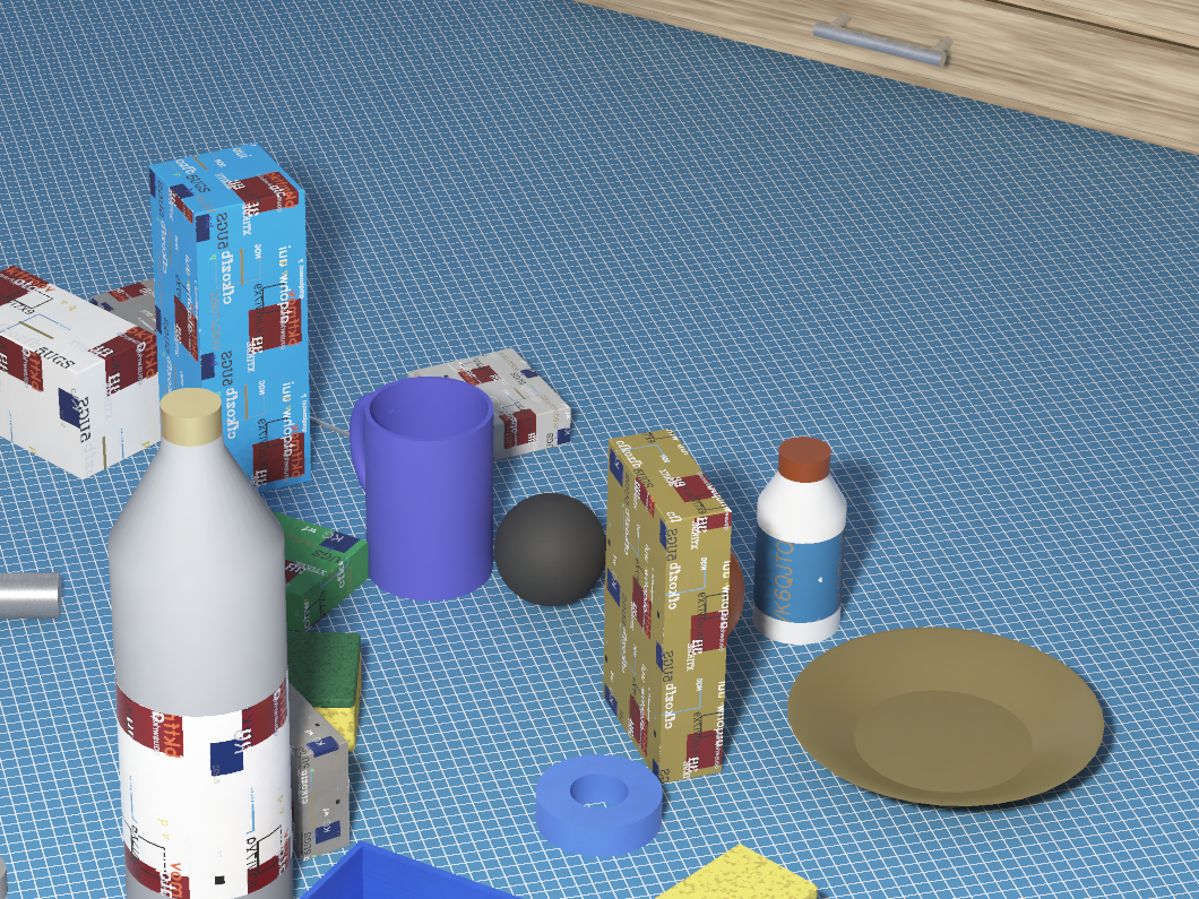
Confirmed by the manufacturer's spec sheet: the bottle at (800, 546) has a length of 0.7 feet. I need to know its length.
0.7 feet.
